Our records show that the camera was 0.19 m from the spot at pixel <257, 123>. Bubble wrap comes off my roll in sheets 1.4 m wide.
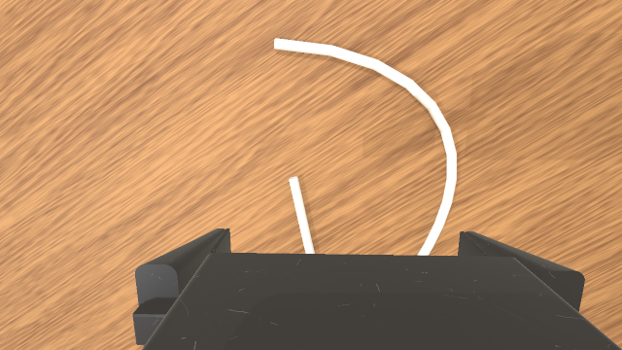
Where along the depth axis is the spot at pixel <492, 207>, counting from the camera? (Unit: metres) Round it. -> The depth is 0.2 m.
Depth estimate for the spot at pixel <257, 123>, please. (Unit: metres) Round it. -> The camera is 0.19 m from the spot at pixel <257, 123>.
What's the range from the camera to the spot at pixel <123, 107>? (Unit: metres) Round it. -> It's 0.19 m away.
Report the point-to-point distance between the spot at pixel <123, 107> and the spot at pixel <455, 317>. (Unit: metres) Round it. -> 0.19 m
